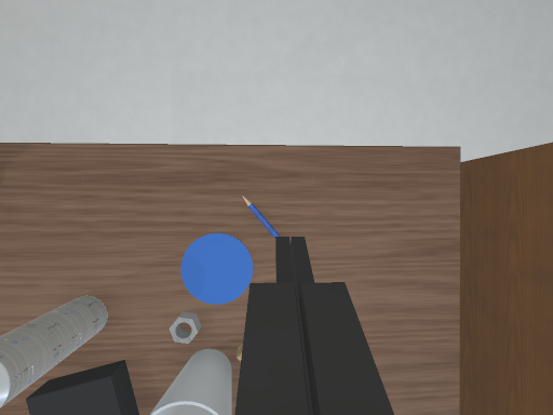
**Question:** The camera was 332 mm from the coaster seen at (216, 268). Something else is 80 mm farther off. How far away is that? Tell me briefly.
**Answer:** Going by the figure you gave, it's 412 mm.

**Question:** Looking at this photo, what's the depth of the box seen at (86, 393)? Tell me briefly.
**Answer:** The box seen at (86, 393) has a depth from the camera of 296 mm.

